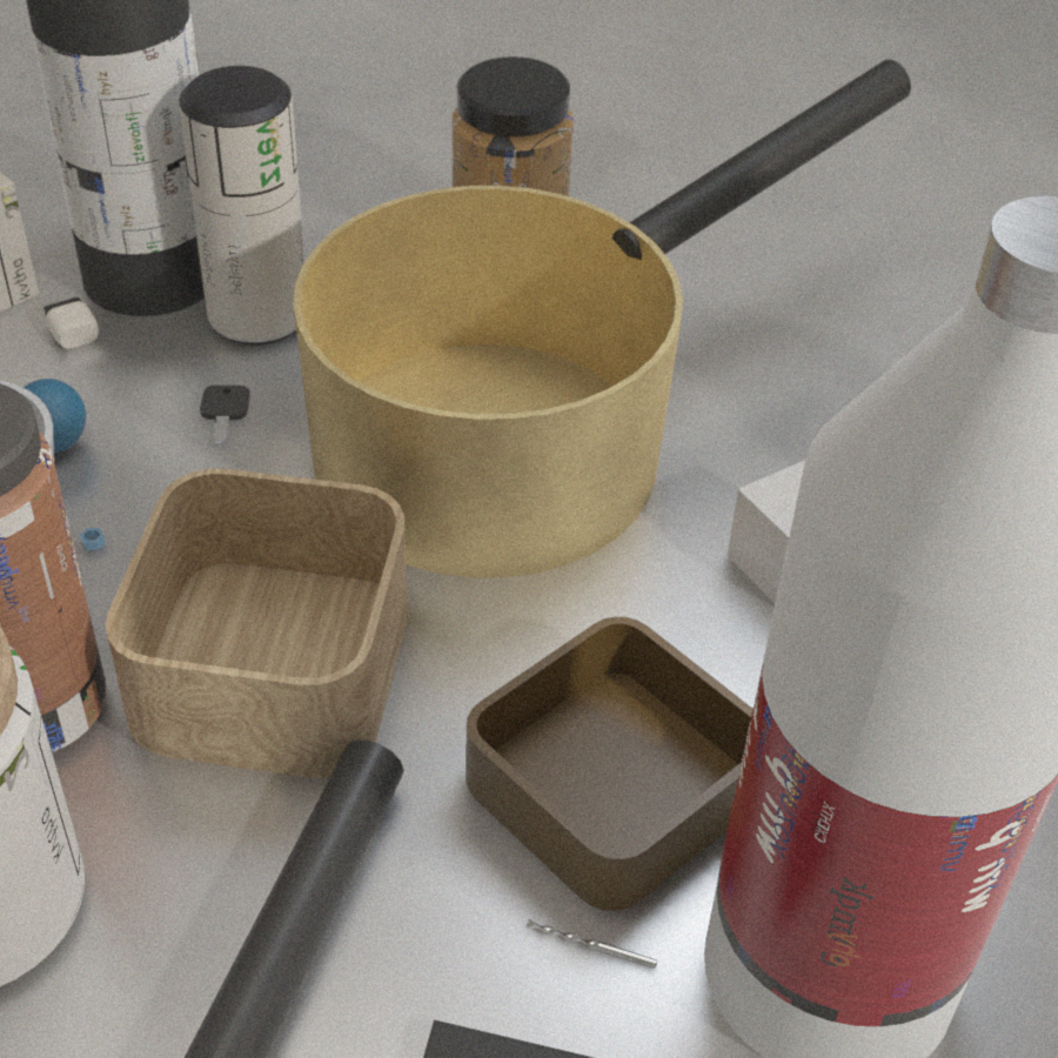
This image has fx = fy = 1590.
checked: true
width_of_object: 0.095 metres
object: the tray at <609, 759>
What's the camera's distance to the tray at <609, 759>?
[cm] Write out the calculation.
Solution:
Real size = 9.5 cm (from the question)
Opposite edges: (526, 670), (709, 844)
Size in pixels = √((709 - 526)² + (844 - 670)²) = 253 px
Distance = focal length · real size / size in pixels = 1590 · 9.5 / 253 = 59.7 cm
